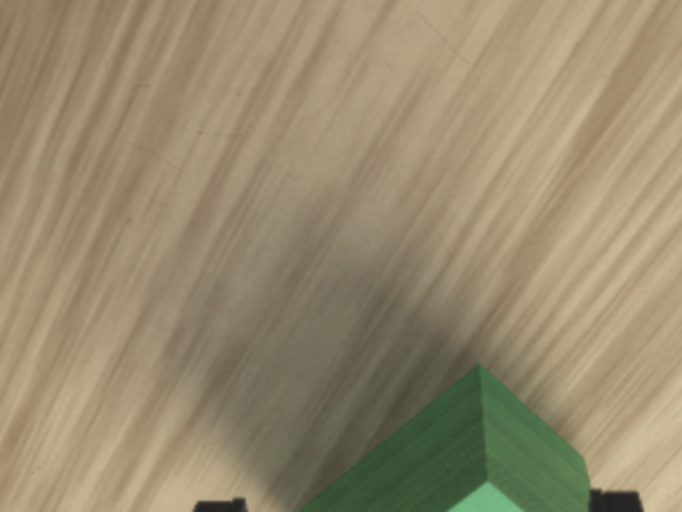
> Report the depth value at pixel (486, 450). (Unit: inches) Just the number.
7
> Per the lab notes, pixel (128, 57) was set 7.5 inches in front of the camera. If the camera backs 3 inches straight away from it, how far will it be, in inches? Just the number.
10.5
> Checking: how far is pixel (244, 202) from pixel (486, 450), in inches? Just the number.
3.3
